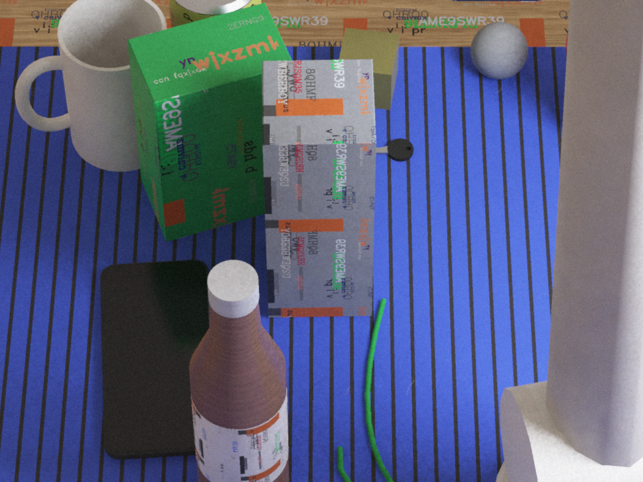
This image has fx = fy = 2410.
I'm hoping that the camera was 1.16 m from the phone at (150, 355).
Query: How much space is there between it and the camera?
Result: The distance from the camera to the phone at (150, 355) is 1.65 m.
